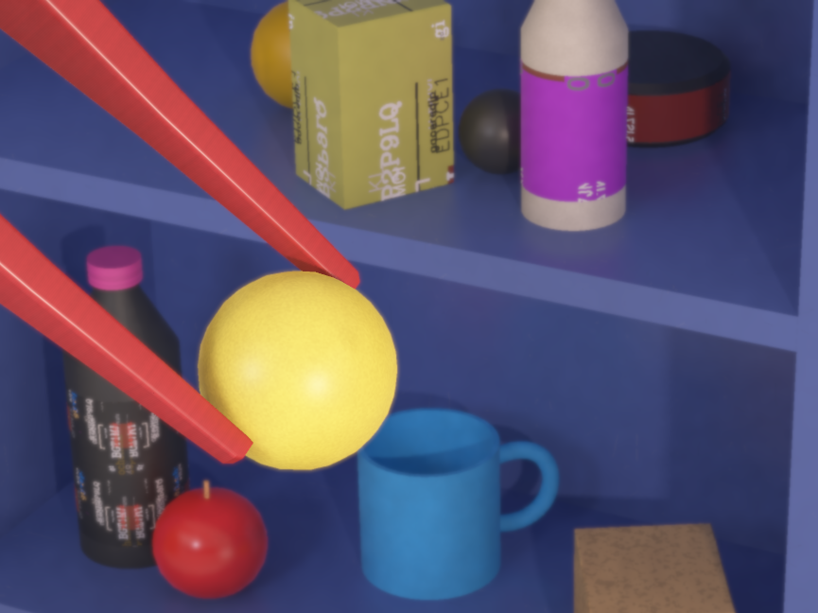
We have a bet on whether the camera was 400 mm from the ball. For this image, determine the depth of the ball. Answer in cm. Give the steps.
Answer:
Actual size ≈ 3.9 cm
Edges: (229, 419), (377, 312)
Size in the image = √((377 − 229)² + (419 − 312)²) = 183 px
Focal length ≈ 2740 px
Distance = focal length × actual size / size in the image = 2740 × 3.9 / 183 = 58.4 cm
